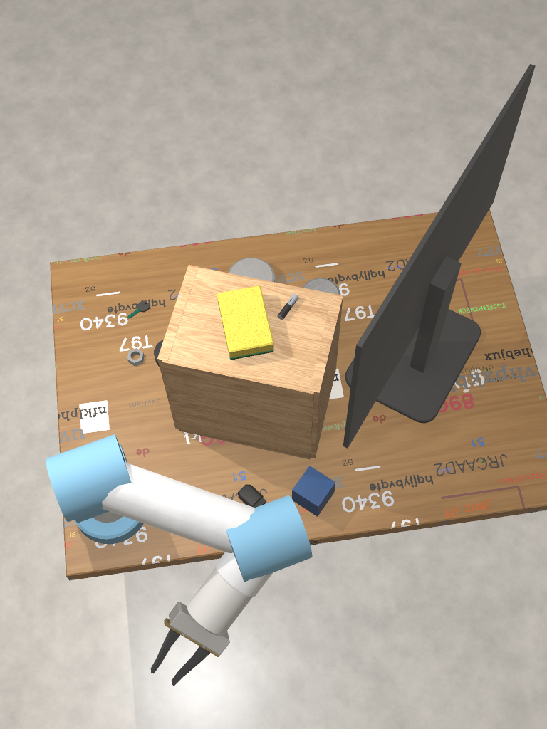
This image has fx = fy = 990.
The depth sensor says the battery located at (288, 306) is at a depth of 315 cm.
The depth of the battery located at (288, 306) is 315 cm.
